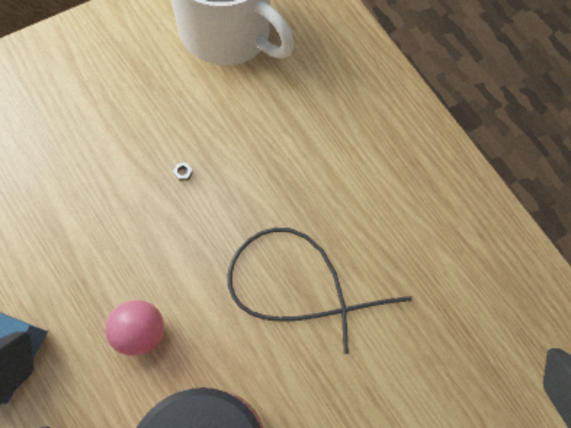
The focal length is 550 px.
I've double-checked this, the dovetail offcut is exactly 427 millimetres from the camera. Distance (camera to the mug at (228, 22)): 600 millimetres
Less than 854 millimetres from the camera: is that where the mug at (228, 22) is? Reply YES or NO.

YES.

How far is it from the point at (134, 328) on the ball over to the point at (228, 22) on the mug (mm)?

Roughly 330 millimetres.

